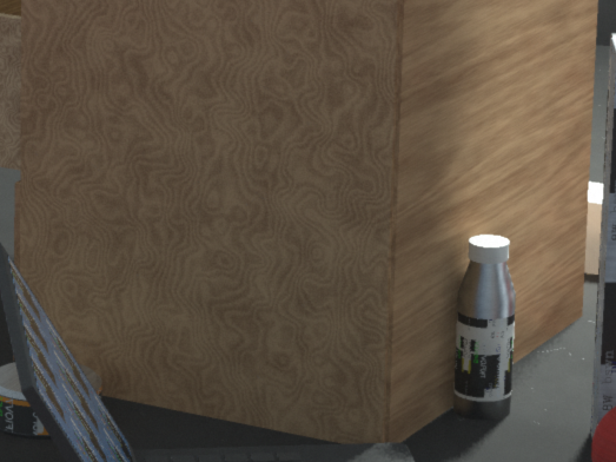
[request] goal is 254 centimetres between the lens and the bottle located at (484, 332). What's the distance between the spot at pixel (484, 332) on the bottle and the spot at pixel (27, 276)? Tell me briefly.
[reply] Roughly 35 centimetres in a straight line.
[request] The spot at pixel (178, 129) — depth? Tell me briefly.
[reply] Close to 271 centimetres.
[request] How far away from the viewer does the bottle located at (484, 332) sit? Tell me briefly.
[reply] 274 centimetres from the camera.
